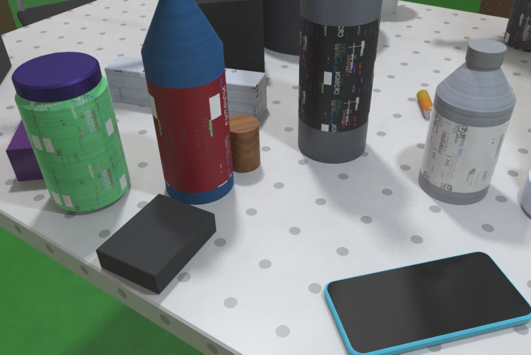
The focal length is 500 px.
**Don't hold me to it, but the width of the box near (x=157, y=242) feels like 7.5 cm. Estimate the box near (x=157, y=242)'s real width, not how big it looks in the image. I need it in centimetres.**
8.5

